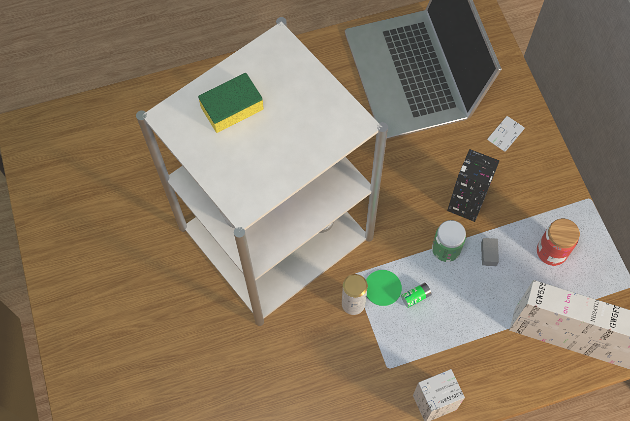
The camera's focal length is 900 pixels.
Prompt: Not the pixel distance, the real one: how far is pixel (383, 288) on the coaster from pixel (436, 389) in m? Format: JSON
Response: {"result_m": 0.3}

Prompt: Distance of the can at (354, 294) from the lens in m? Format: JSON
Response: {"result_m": 1.91}

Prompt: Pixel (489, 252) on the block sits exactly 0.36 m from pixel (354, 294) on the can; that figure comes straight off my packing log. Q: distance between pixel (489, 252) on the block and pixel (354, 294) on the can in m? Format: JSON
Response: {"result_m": 0.36}

